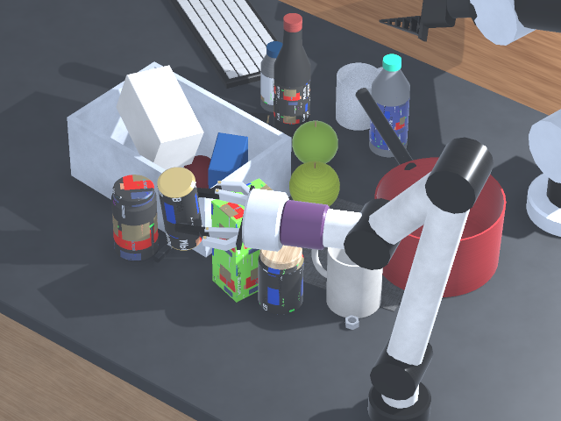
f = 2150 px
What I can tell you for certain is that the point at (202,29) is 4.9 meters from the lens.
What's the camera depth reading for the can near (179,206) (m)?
3.84 meters
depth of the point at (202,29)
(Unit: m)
4.9 meters
